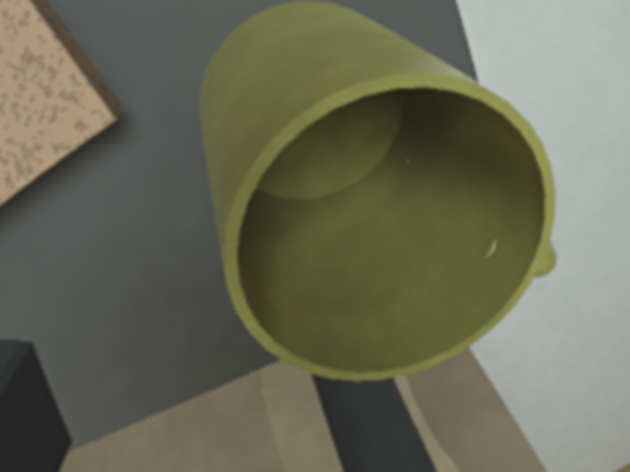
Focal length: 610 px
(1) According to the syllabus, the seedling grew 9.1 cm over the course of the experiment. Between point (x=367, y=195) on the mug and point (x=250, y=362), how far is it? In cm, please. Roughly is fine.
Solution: Going straight from point (x=367, y=195) on the mug to point (x=250, y=362) covers 11 cm.
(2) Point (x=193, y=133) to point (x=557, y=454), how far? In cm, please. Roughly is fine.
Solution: The straight-line distance between point (x=193, y=133) and point (x=557, y=454) is 194 cm.
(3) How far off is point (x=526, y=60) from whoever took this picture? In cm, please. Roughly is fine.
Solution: The range from the camera to point (x=526, y=60) is 111 cm.
